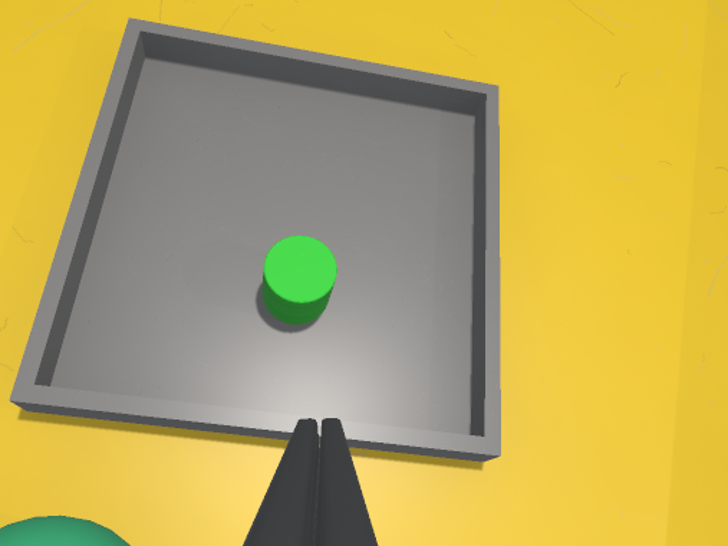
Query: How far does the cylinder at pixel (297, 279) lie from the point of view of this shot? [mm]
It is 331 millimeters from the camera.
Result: That's 331 millimeters.
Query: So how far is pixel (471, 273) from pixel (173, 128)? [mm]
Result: Straight line: 207 millimeters.
